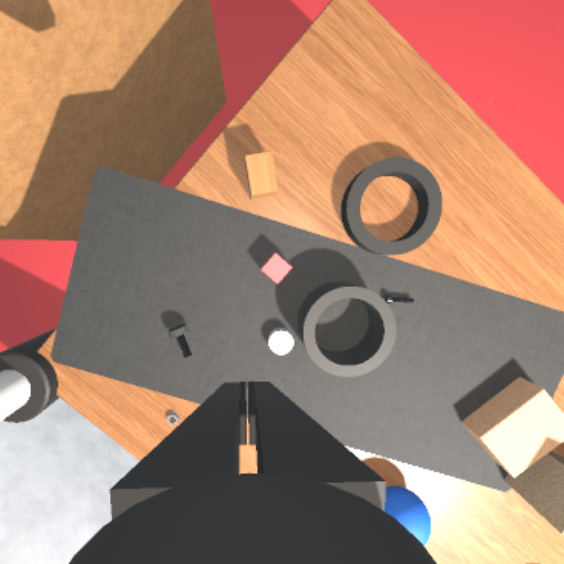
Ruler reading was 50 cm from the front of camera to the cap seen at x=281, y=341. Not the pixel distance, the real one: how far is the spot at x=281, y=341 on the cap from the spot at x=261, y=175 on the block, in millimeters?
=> 240
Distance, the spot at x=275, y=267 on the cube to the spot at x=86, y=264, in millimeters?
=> 287
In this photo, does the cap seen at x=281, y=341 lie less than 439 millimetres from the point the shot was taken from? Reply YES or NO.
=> NO.
